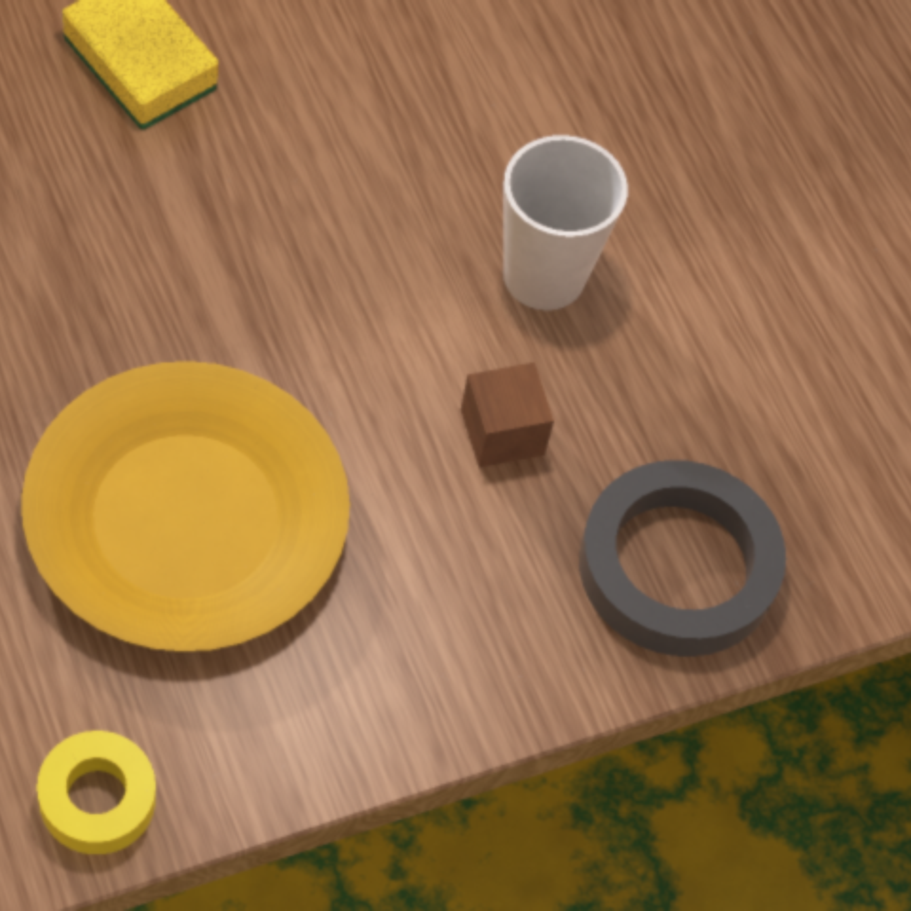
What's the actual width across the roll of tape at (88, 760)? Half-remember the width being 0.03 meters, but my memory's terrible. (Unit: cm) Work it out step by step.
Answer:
Distance from the camera ~ 128.3 cm
Edge pixels: (38, 792), (154, 792)
Size in pixels = 154 - 38 = 116 px
Focal length ~ 2450 px
True size = distance from the camera * size in pixels / focal length = 128.3 * 116 / 2450 = 6.1 cm
